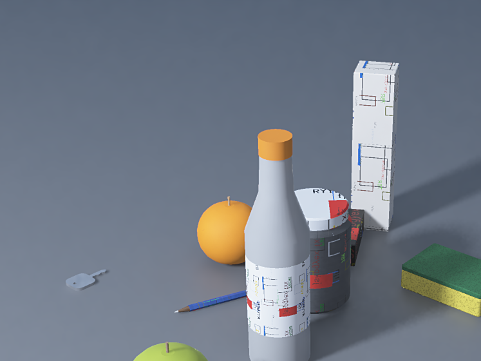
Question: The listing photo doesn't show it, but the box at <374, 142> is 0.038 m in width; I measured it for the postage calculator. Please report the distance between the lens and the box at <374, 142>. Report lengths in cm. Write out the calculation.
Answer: Real size ≈ 3.8 cm (as stated)
Edge pixels: (352, 145), (395, 146)
Apparent size = √((395 − 352)² + (146 − 145)²) = 43 px
Focal length ≈ 1060 px
Depth = focal length × real size / apparent size = 1060 × 3.8 / 43 = 93.7 cm
